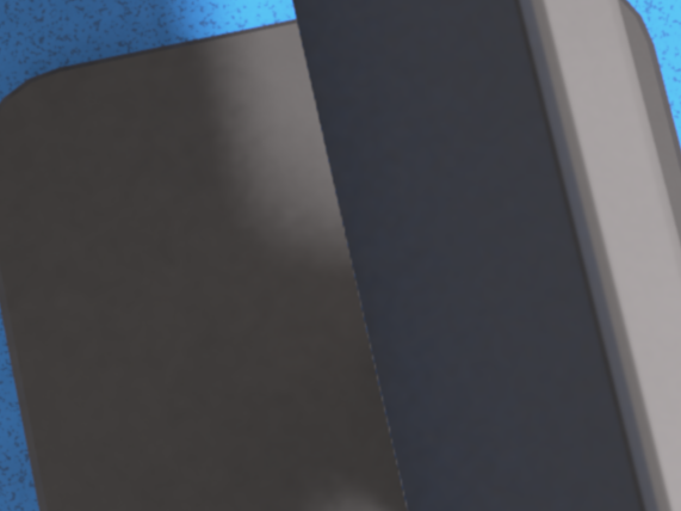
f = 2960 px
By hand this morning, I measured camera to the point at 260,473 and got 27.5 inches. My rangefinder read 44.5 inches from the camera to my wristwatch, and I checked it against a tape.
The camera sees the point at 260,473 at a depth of 27.5 inches.
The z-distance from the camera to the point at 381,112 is 18.9 inches.
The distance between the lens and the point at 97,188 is 28.3 inches.
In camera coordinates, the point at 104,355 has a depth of 27.8 inches.
